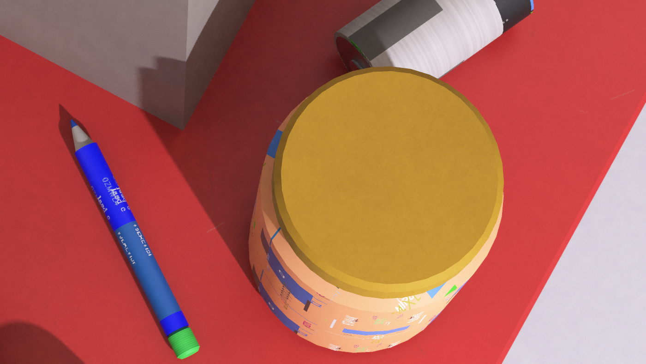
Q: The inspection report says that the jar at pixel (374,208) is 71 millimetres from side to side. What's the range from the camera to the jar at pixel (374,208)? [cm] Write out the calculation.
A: Actual size ≈ 7.1 cm, as given
Opposite edges: (274, 135), (467, 280)
Apparent size = sqrt((467 - 274)^2 + (280 - 135)^2) = 241 px
Focal length ≈ 2020 px
Depth = focal length * actual size / apparent size = 2020 * 7.1 / 241 = 59.5 cm
